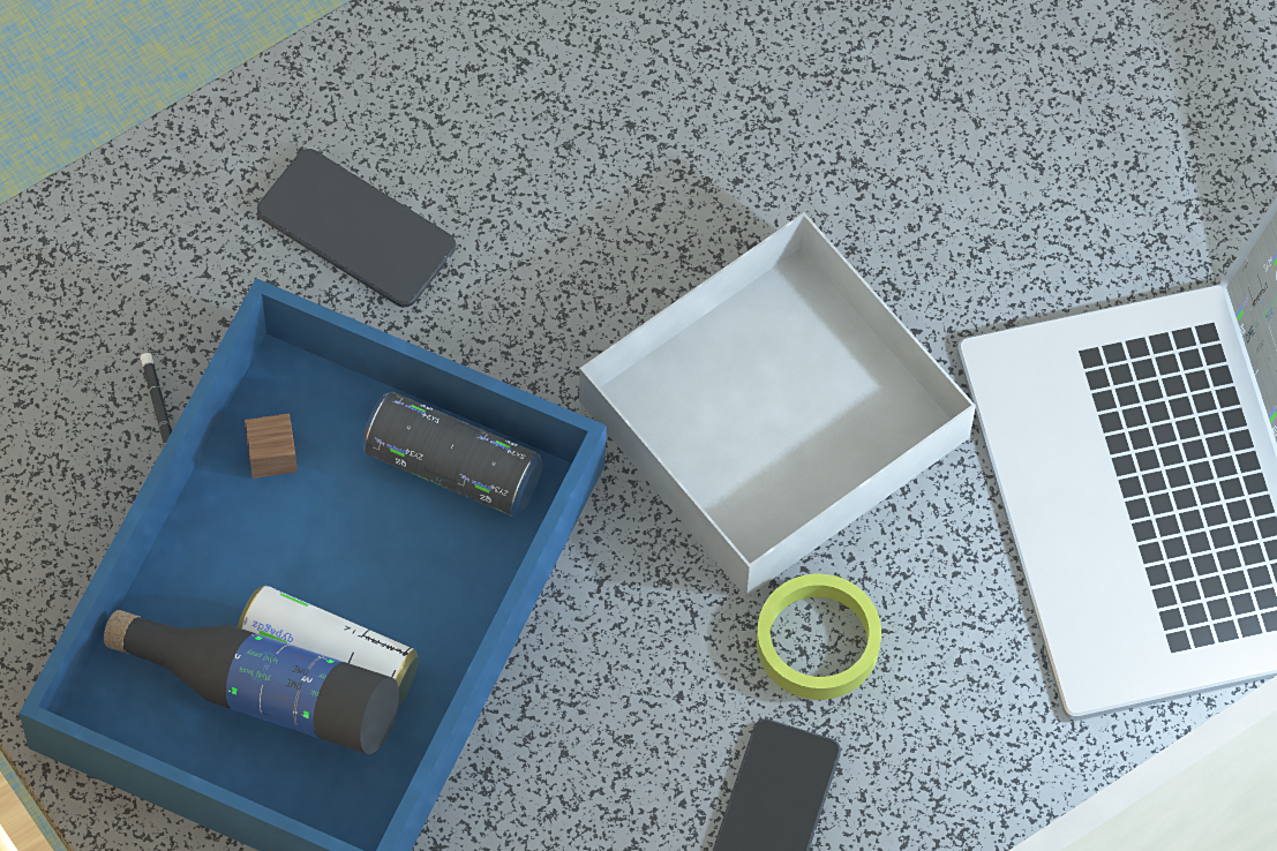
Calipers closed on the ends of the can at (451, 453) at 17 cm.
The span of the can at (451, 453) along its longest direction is 17 cm.
